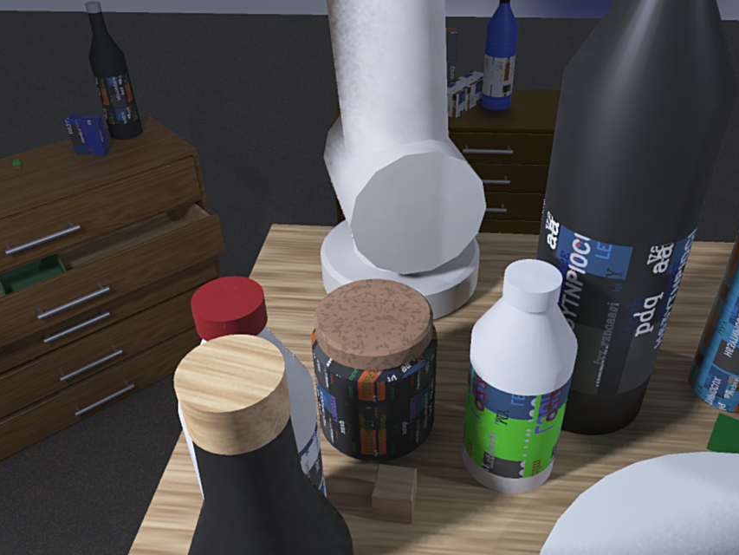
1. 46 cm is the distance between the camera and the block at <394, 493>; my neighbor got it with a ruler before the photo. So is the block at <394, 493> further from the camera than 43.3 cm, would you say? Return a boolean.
True
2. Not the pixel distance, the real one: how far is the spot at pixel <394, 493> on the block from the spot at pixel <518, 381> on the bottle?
12 cm
